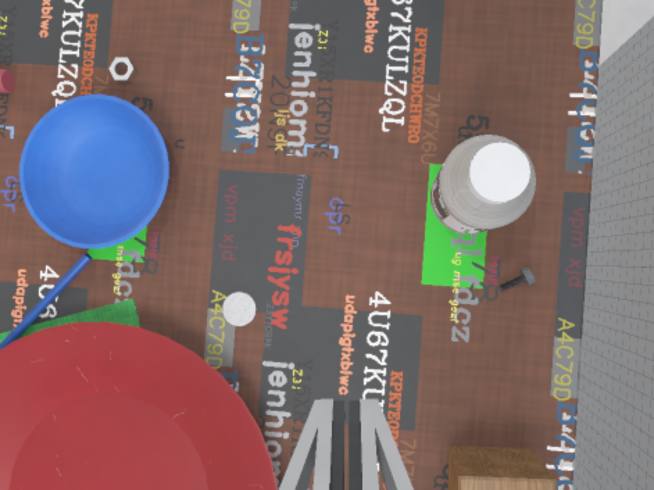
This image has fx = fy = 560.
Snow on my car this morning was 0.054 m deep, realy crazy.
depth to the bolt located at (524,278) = 0.37 m.
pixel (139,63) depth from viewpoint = 0.41 m.
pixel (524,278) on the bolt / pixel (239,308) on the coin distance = 0.2 m.
